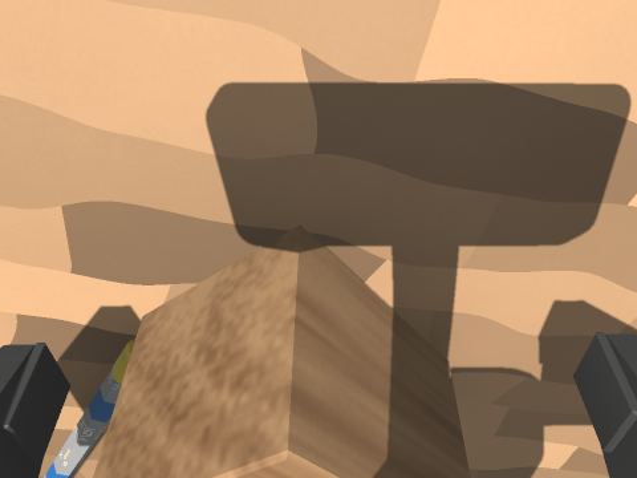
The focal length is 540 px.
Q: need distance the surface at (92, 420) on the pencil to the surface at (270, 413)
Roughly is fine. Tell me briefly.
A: Just about 10 centimeters.
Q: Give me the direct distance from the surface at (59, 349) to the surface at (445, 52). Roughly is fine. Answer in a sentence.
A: I'd say 12 centimeters.
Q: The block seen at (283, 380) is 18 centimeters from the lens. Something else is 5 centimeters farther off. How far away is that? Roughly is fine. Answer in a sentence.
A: That would be 23 centimeters.
